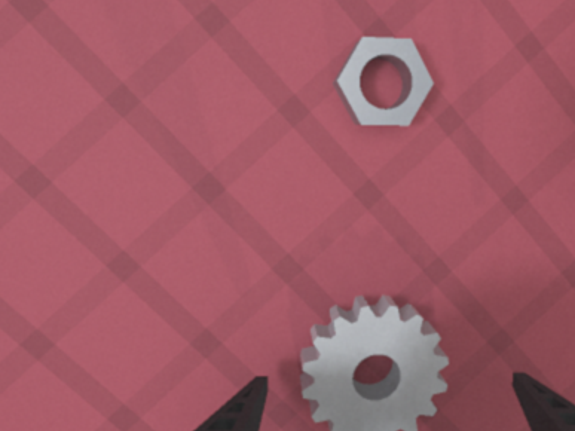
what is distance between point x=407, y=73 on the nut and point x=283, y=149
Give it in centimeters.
4.6
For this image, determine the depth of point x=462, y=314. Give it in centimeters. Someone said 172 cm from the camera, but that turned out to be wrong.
19.6
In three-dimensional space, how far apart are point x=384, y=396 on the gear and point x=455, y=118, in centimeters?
9.6
